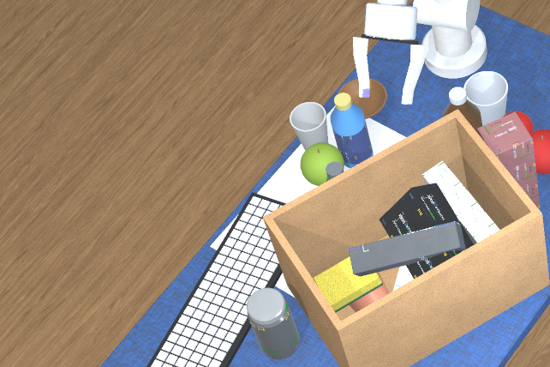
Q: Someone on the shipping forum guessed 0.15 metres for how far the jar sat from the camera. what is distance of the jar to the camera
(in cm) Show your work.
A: True span: about 6.8 cm
Edges: (253, 331), (291, 316)
Span in the image = sqrt((291 - 253)^2 + (331 - 316)^2) = 41 px
Focal length: about 1620 px
Distance = focal length * true span / span in the image = 1620 * 6.8 / 41 = 268.7 cm
